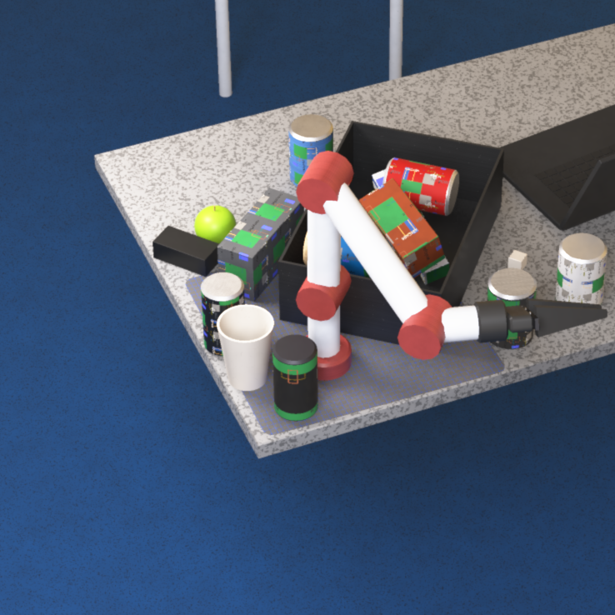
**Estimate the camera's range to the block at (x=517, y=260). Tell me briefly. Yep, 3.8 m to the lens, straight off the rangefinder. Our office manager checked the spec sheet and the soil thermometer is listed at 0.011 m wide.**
The camera sees the block at (x=517, y=260) at a depth of 3.8 m.

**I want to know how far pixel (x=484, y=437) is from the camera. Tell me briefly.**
The camera is separated from pixel (x=484, y=437) by 4.43 m.

